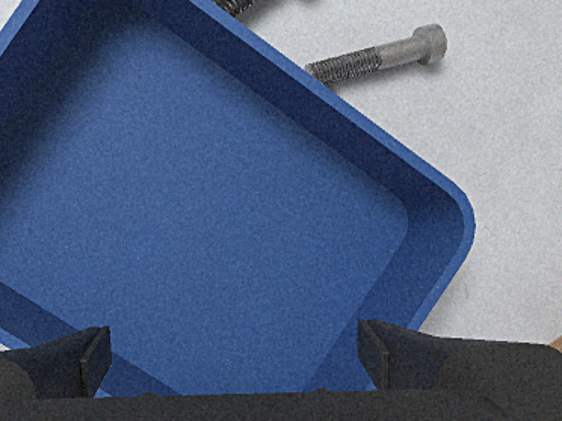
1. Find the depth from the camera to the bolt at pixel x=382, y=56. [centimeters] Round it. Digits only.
35
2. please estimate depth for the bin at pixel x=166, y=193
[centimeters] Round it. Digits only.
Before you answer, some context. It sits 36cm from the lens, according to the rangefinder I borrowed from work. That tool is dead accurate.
36
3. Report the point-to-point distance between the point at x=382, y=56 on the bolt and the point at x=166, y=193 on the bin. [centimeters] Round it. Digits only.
17
